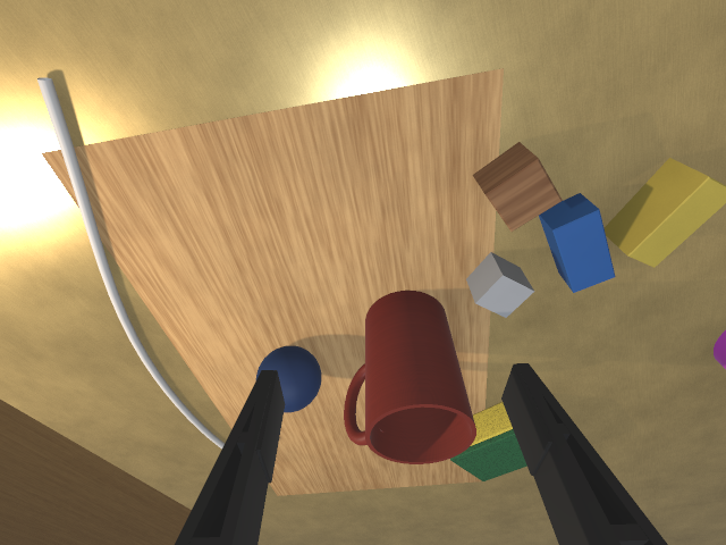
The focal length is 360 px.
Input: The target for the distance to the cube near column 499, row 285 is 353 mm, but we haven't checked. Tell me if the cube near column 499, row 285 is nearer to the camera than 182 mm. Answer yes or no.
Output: No
